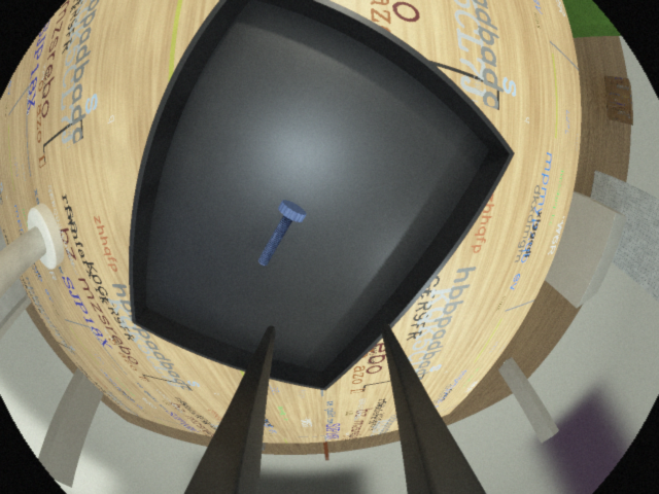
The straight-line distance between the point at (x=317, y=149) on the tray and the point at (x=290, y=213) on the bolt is 4.8 centimeters.
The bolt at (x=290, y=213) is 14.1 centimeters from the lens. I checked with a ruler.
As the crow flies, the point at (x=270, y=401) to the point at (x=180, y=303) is 23 centimeters.
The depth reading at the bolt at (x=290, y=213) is 14.1 centimeters.
